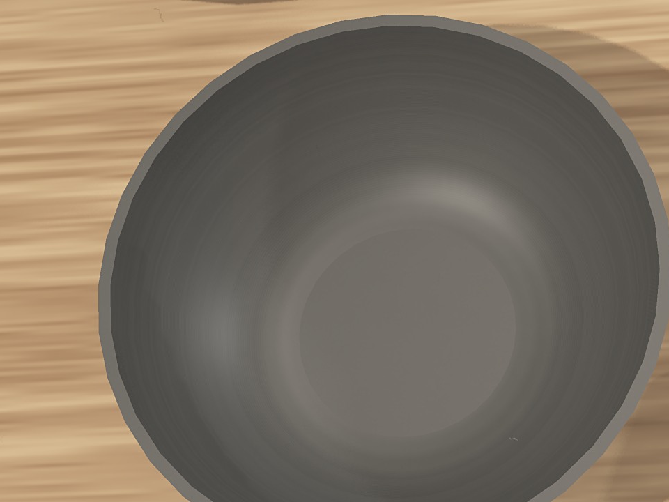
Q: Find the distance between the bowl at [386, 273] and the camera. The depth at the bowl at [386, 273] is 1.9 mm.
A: About 581 mm, going by the photo. Is 1.9 mm a typo?
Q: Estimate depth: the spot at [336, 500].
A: 553 mm
